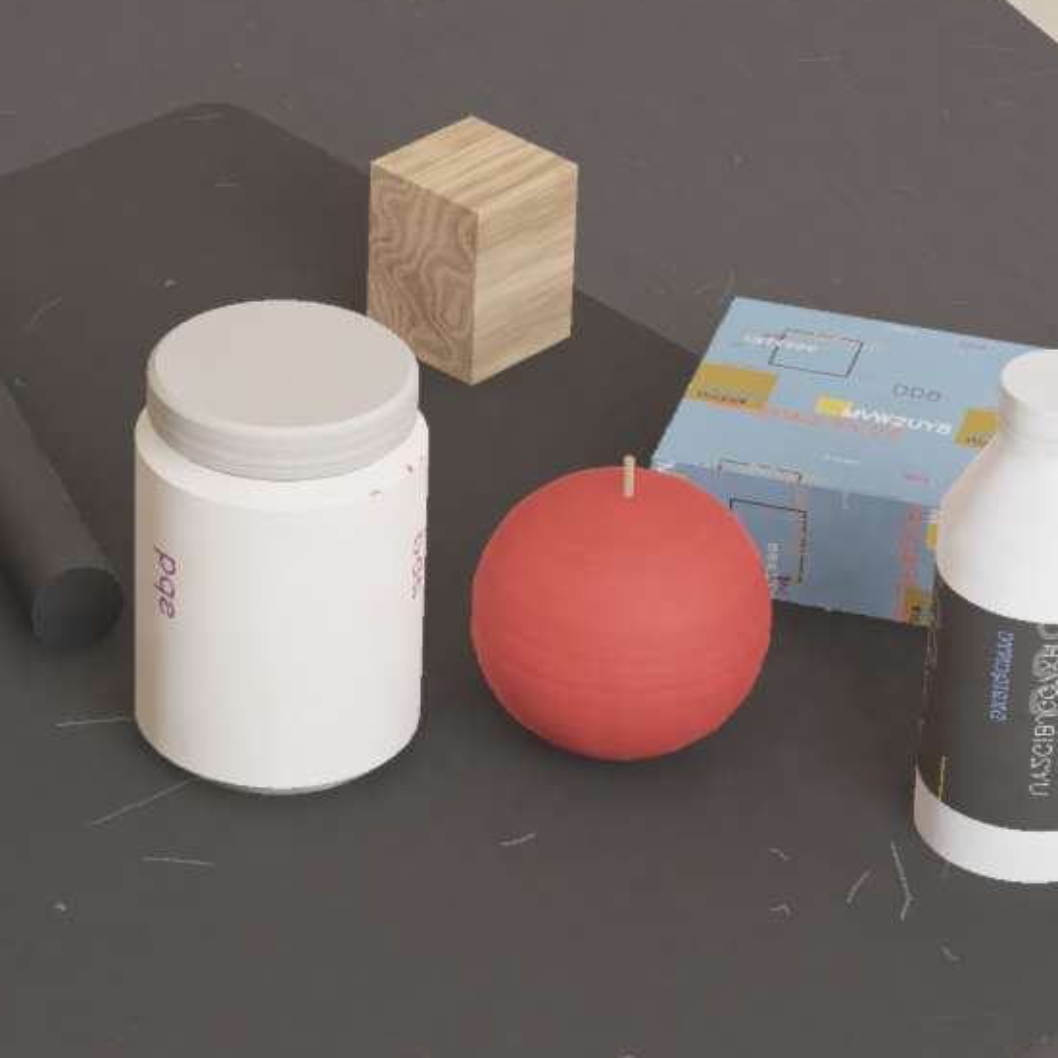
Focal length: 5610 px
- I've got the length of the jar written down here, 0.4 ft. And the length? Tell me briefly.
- 0.4 ft.
